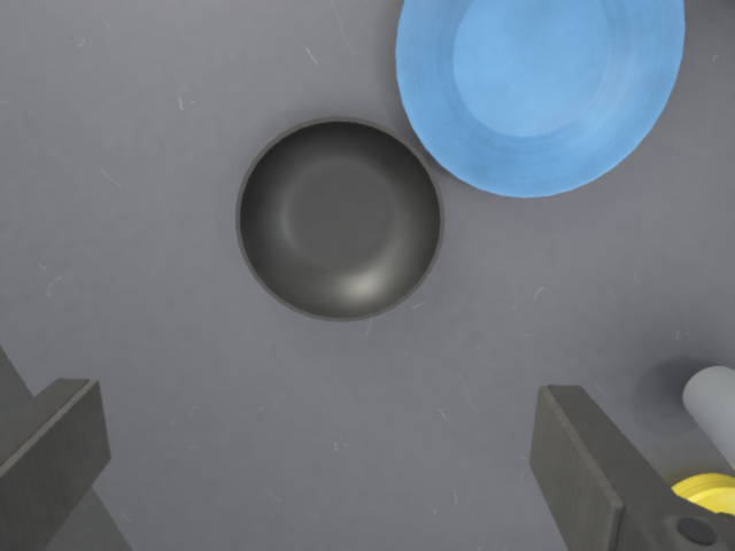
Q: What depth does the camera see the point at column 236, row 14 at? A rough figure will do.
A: 33 centimeters
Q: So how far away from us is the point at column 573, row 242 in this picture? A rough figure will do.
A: 38 centimeters
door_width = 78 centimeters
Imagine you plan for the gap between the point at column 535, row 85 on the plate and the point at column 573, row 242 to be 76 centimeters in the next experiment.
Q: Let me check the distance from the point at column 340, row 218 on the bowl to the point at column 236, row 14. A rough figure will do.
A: 15 centimeters
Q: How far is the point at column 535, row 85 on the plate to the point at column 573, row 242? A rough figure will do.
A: 12 centimeters
